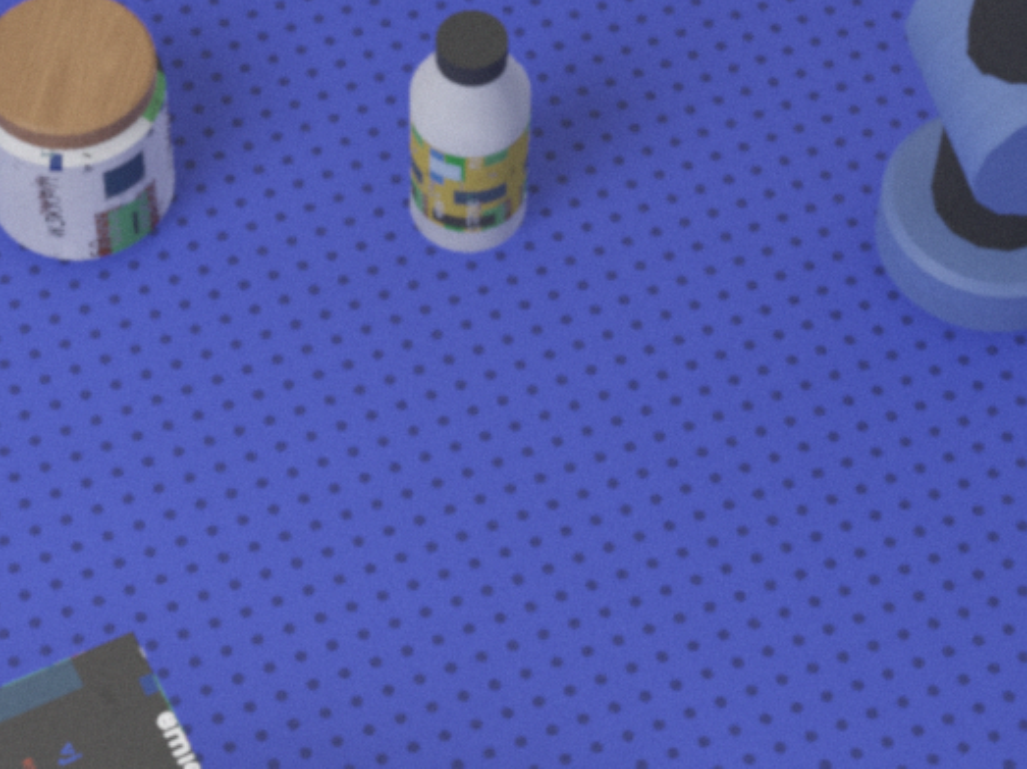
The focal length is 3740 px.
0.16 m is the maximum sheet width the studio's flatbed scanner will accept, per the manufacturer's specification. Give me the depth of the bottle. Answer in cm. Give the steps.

Physical size ≈ 4.9 cm
Endpoints: (411, 130), (529, 130)
Size in pixels = 529 - 411 = 118 px
Depth = focal length · physical size / size in pixels = 3740 · 4.9 / 118 = 155.3 cm
